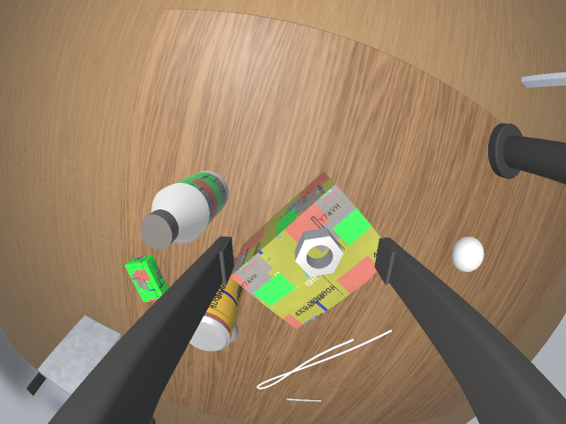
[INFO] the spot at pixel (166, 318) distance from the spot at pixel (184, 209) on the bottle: 0.143 m
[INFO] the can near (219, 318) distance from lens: 0.212 m
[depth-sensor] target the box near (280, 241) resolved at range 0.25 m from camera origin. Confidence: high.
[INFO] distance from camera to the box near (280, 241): 0.25 m
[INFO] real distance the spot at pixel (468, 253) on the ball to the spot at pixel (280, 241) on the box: 0.298 m
